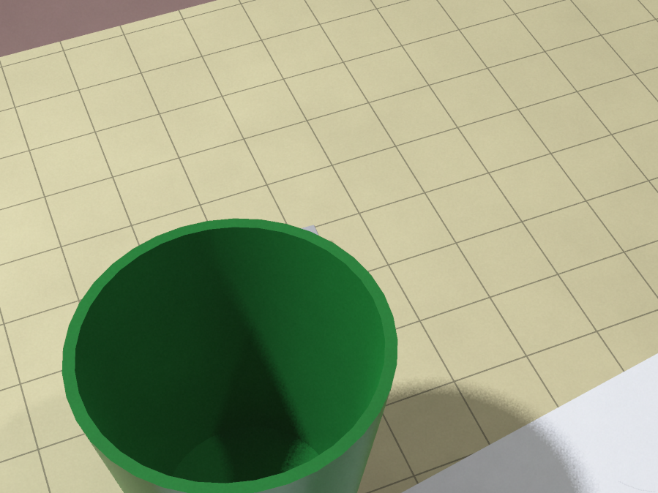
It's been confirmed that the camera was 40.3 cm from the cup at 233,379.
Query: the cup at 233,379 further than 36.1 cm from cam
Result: yes
